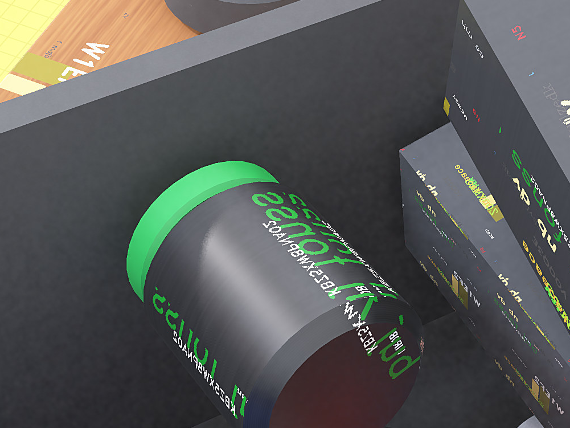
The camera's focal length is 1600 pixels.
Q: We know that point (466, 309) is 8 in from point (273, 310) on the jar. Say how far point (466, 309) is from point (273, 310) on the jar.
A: 8 in
